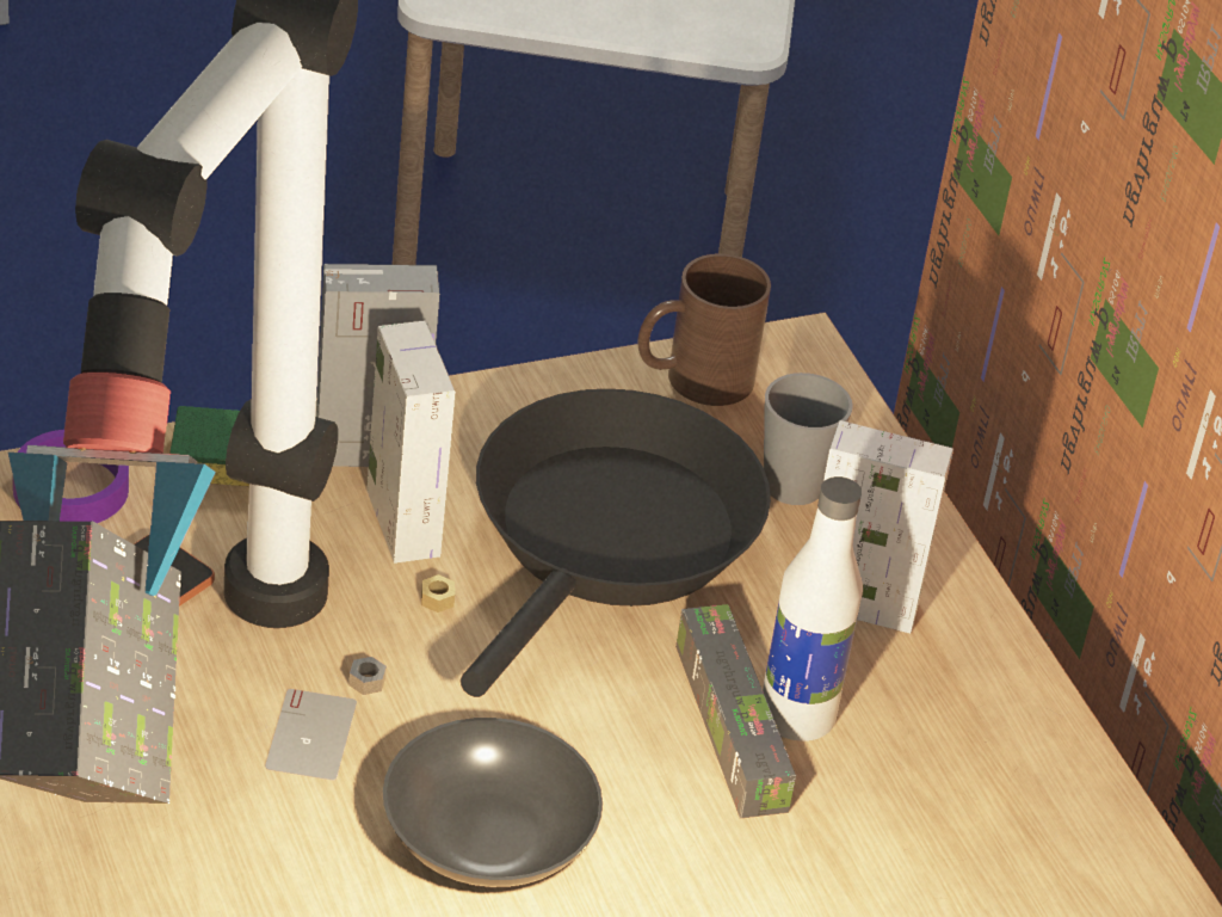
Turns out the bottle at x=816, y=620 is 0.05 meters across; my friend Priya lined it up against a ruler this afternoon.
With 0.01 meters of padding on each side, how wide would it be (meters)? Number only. 0.07
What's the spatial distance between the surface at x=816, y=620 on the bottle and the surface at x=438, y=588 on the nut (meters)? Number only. 0.28
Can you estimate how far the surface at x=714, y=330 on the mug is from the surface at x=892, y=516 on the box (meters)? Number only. 0.25
